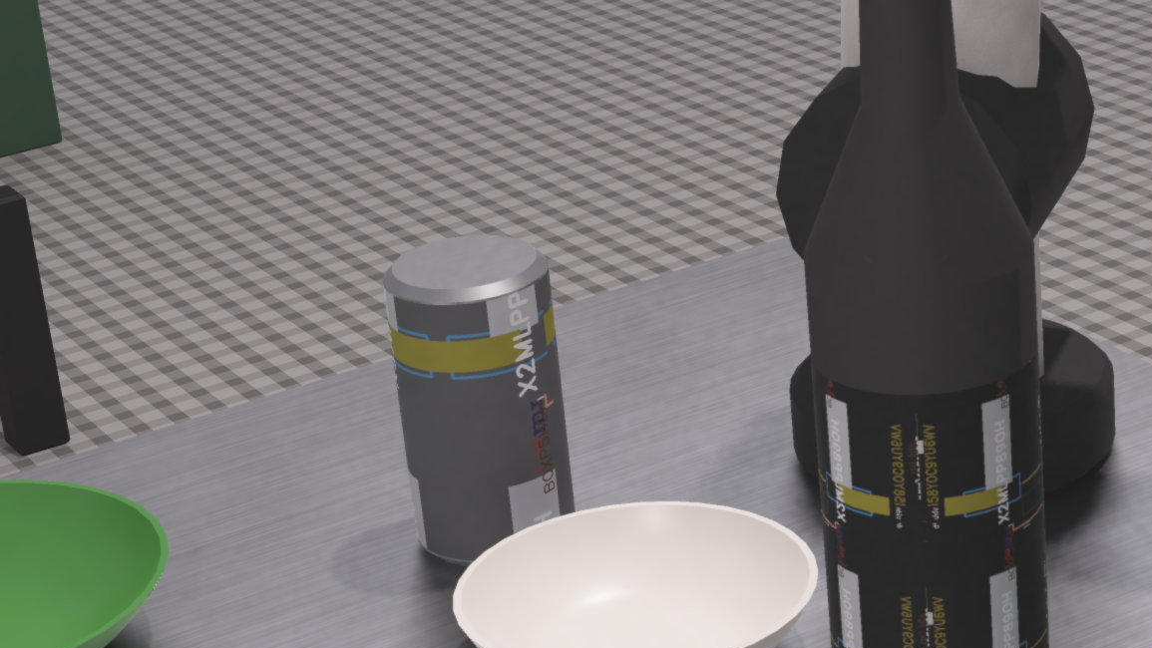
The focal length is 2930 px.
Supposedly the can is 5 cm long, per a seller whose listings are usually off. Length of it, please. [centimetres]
12.4 cm.
